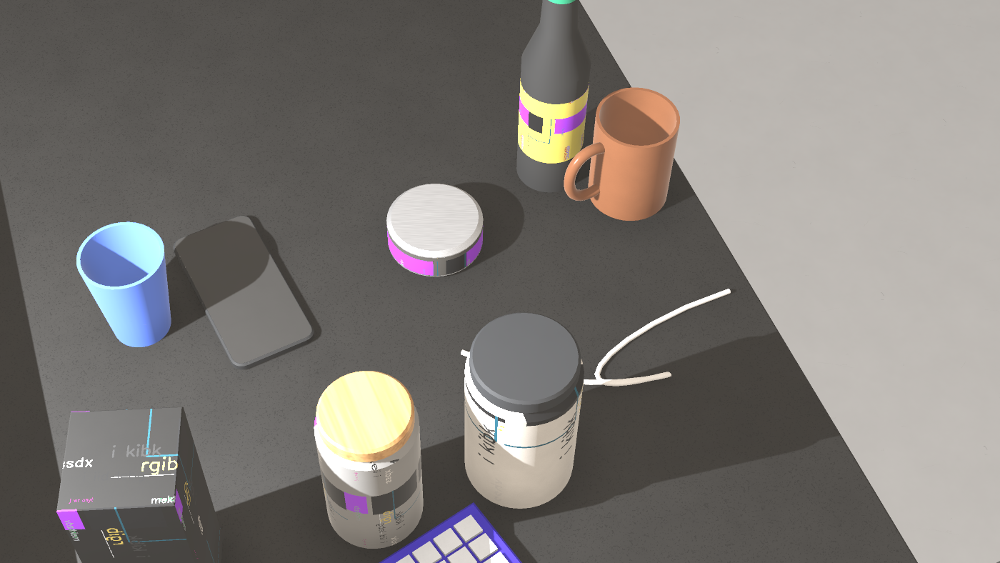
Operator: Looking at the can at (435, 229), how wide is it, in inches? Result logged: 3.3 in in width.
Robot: 3.3 in
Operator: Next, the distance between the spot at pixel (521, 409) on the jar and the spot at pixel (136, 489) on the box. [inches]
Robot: roughly 10.5 in
